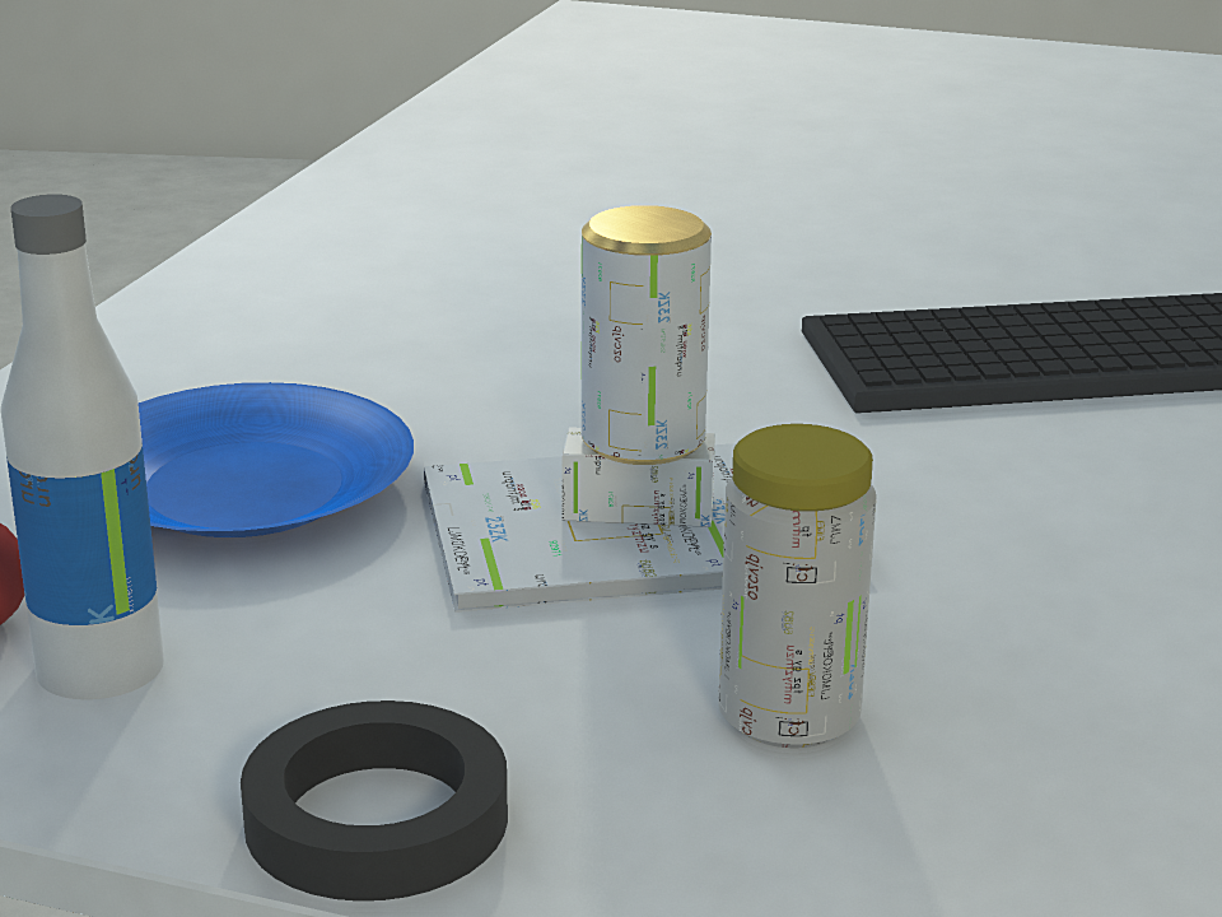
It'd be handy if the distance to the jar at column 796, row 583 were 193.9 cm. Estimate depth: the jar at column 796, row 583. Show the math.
Real span ≈ 6.4 cm
Edges: (724, 582), (870, 589)
Span in pixels = √((870 − 724)² + (589 − 582)²) = 146 px
Focal length ≈ 2070 px
Depth = focal length × real span / span in pixels = 2070 × 6.4 / 146 = 90.7 cm
